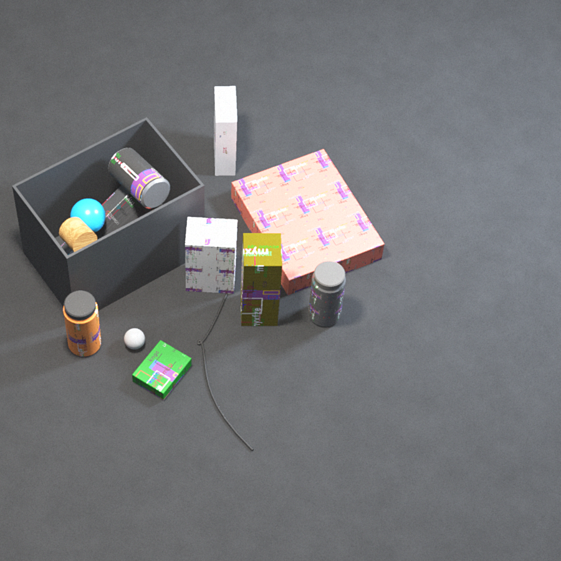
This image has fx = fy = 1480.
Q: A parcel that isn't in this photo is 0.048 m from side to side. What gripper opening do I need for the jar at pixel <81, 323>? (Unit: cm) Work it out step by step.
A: Depth ~ 273.9 cm
Endpoints: (65, 325), (98, 321)
Apparent span = sqrt((98 - 65)**2 + (325 - 321)**2) = 33 px
True span = depth * apparent span / focal length = 273.9 * 33 / 1480 = 6.1 cm
